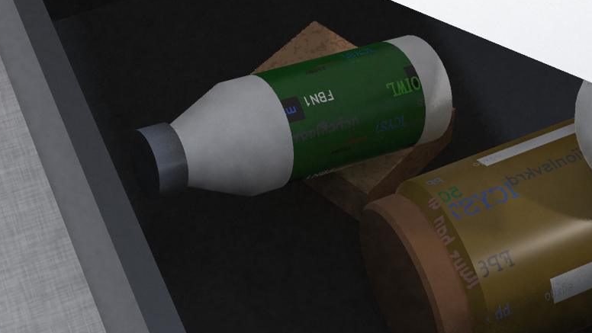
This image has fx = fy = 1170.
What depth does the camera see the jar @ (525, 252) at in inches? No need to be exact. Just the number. 18
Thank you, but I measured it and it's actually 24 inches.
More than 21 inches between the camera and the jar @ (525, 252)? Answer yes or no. Yes.
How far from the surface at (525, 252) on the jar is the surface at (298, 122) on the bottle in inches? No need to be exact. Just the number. 6
